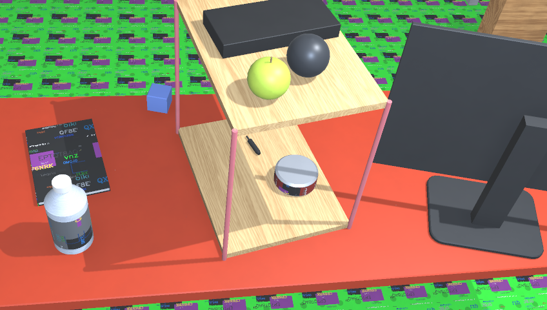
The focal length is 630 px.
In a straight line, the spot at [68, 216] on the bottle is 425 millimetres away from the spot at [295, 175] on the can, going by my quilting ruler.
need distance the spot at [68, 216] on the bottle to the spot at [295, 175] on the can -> It comes to 425 millimetres.
